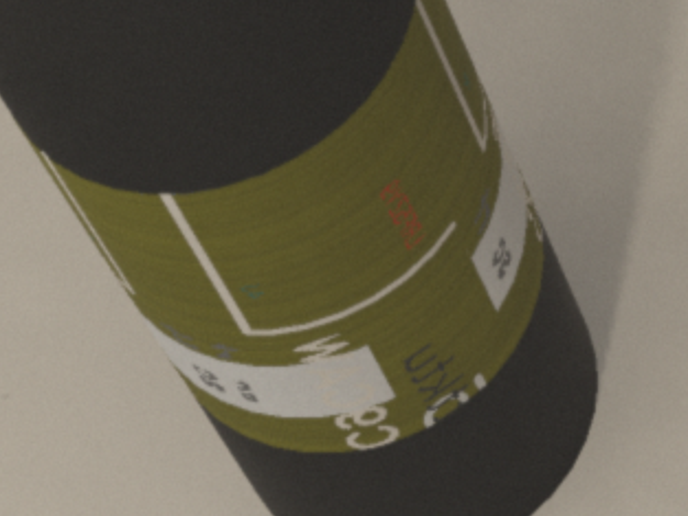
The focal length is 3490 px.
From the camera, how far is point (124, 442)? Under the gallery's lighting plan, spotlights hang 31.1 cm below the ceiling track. 57.7 cm
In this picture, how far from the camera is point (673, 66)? 58.5 cm
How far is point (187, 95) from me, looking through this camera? 43.7 cm
